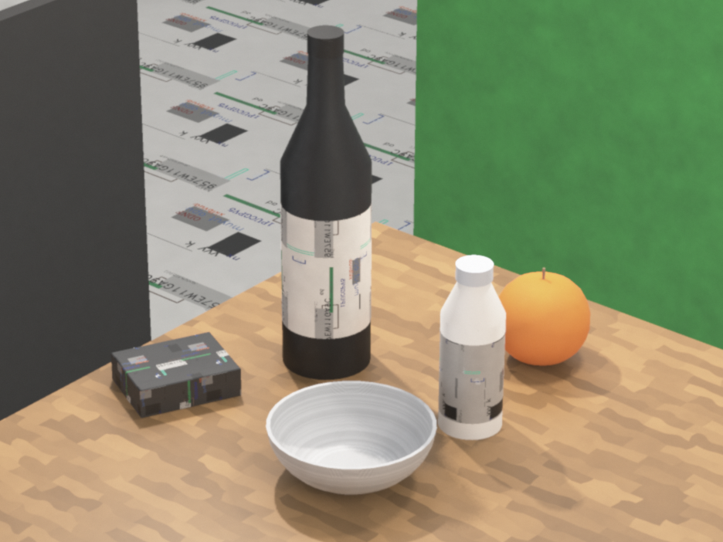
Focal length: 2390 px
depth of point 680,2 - 308 centimetres
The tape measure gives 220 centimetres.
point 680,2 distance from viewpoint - 220 centimetres
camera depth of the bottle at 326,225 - 140 centimetres
